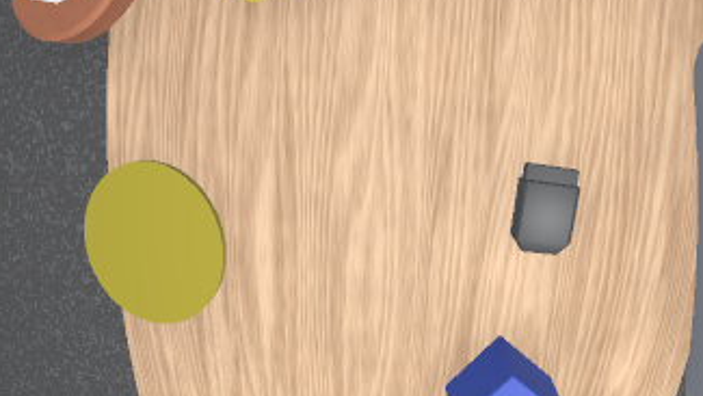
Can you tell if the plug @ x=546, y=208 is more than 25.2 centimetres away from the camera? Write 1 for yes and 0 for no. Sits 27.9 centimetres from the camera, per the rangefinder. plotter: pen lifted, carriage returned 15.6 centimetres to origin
1.
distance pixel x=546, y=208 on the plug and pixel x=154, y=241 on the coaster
Roughly 26.7 centimetres.
